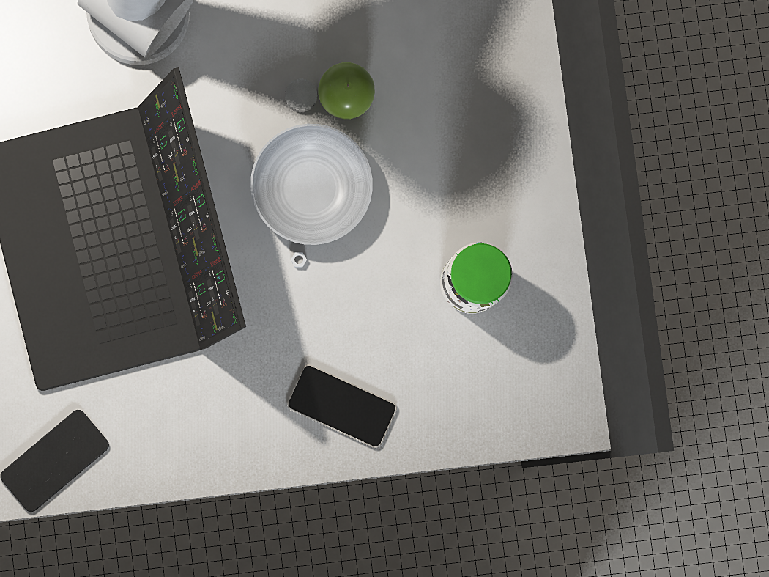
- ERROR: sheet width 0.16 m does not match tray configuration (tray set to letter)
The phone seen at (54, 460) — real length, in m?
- 0.14 m
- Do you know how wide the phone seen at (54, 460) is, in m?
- 0.07 m
